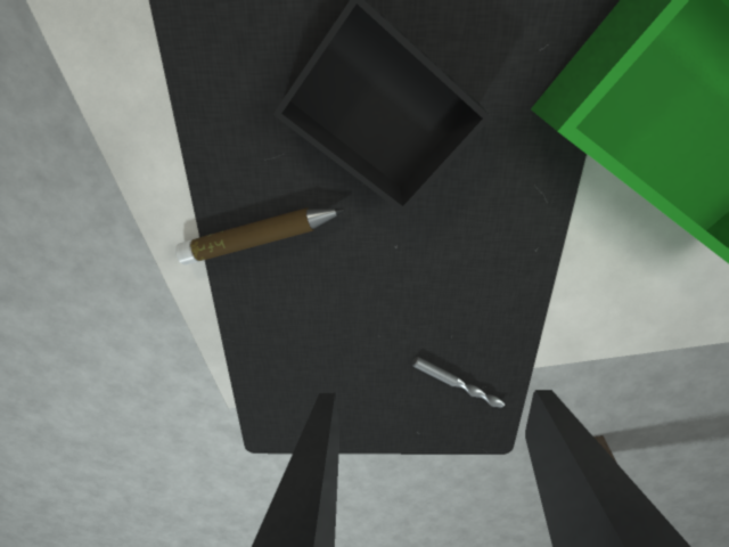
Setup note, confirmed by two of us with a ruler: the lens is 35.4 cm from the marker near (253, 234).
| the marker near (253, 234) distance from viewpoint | 35.4 cm |
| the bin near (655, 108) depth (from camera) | 31.7 cm |
